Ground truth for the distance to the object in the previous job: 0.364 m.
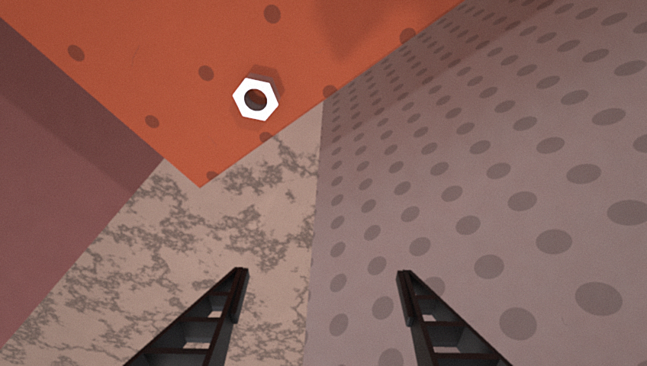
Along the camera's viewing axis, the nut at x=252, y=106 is 0.22 m out.
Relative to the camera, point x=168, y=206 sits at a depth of 1.102 m.
